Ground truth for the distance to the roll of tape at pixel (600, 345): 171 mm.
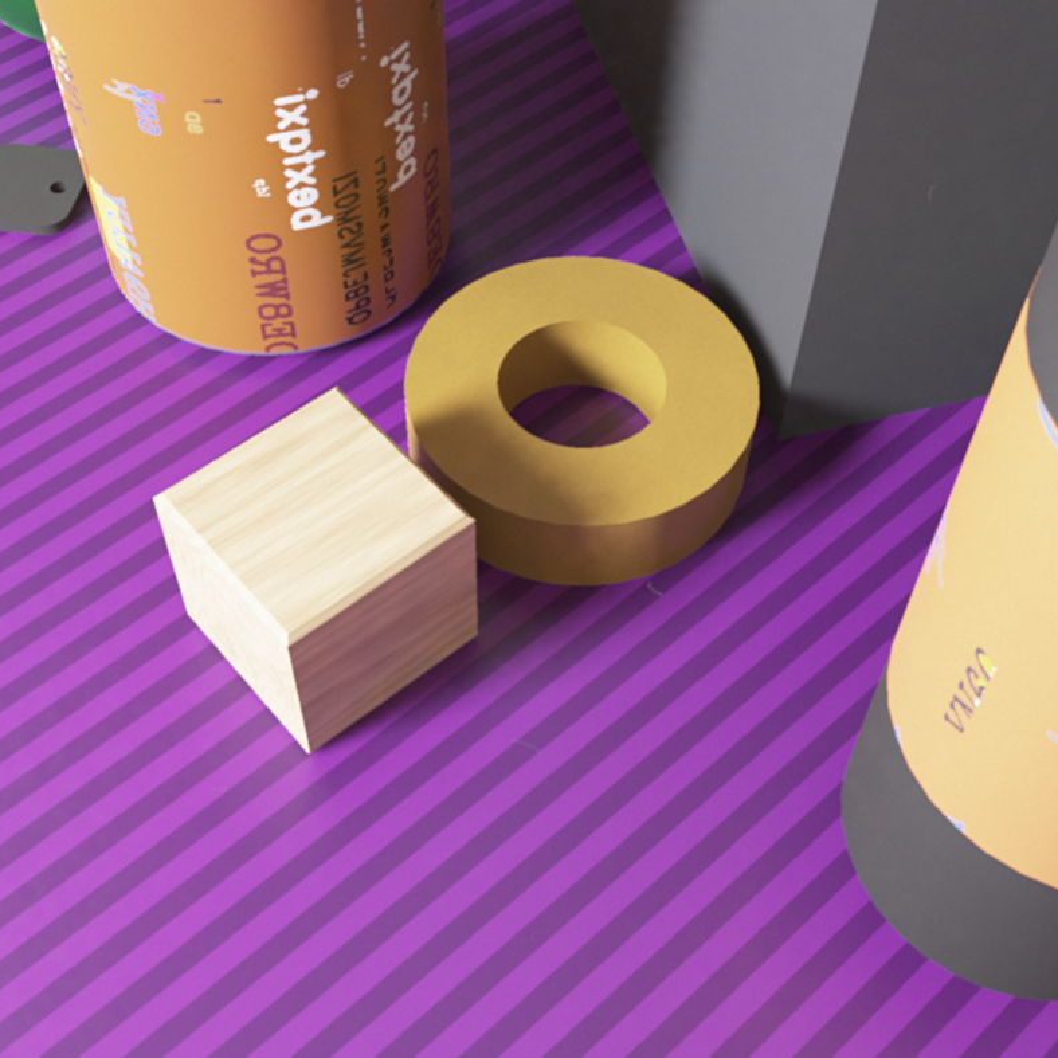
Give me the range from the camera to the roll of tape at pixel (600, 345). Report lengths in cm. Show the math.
Distance from the camera ≈ 17.1 cm (your figure)
No estimate is needed, so the answer is 17.1 cm.
